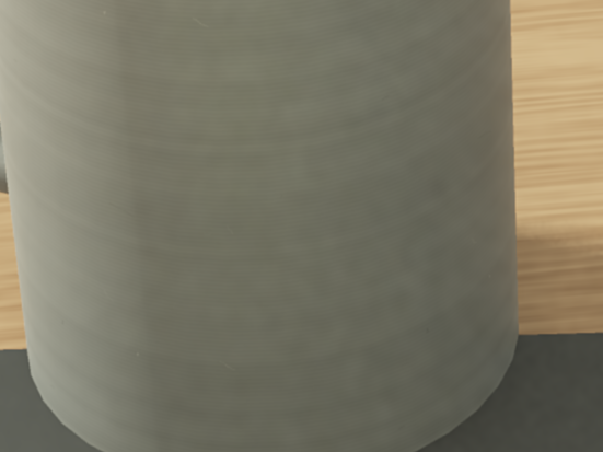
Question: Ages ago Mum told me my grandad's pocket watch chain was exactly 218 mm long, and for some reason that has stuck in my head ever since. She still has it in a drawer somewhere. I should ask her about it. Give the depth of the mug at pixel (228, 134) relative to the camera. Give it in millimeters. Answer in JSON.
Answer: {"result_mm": 484}

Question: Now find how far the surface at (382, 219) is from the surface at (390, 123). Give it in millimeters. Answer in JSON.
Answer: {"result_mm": 15}

